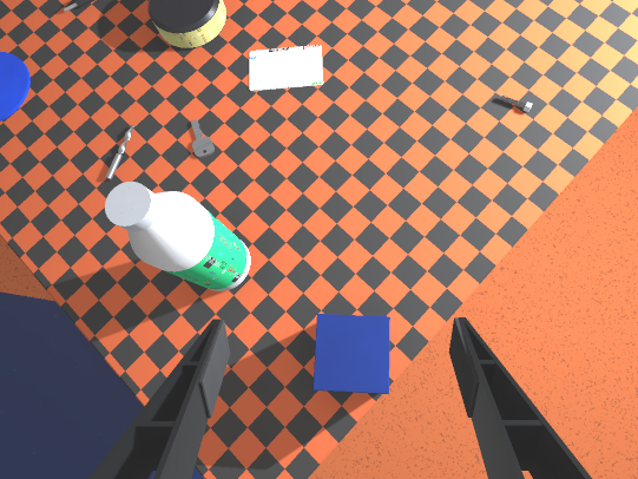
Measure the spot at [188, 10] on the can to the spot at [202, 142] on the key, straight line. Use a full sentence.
The vector from the spot at [188, 10] on the can to the spot at [202, 142] on the key has a length of 15.4 centimetres.
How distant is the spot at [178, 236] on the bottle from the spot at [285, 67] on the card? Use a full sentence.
The straight-line distance between the spot at [285, 67] on the card and the spot at [178, 236] on the bottle is 28.7 centimetres.
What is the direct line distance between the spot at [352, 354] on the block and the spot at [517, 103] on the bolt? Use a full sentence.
From the spot at [352, 354] on the block to the spot at [517, 103] on the bolt it is 32.1 centimetres.
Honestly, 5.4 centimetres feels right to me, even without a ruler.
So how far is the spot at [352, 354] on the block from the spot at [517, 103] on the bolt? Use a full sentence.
The distance from the spot at [352, 354] on the block to the spot at [517, 103] on the bolt is 32.1 centimetres.
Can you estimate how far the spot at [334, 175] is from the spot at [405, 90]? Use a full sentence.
The Euclidean distance from the spot at [405, 90] to the spot at [334, 175] measures 12.8 centimetres.
